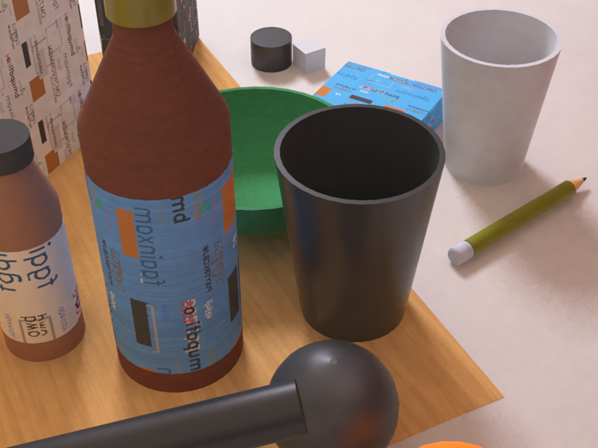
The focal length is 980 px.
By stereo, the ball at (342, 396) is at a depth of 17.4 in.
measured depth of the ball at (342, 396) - 17.4 in
